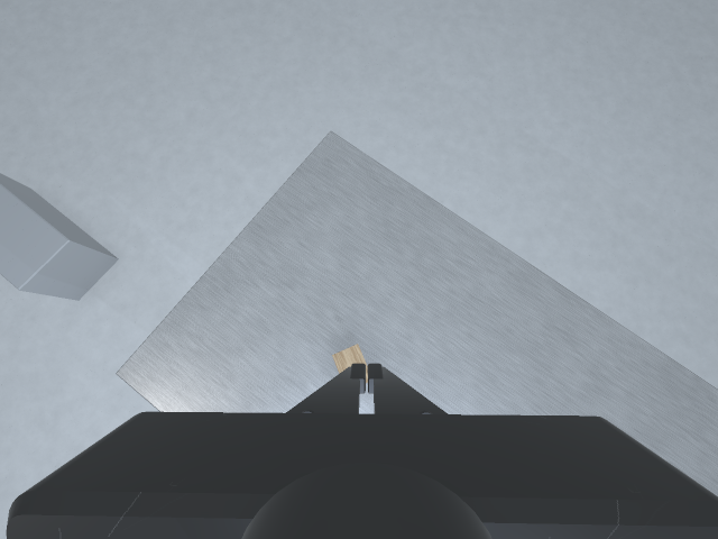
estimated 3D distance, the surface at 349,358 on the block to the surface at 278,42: 1.924 m
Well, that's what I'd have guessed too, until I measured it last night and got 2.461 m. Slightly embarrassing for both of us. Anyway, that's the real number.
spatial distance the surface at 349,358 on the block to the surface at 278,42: 2.461 m
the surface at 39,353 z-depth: 1.68 m
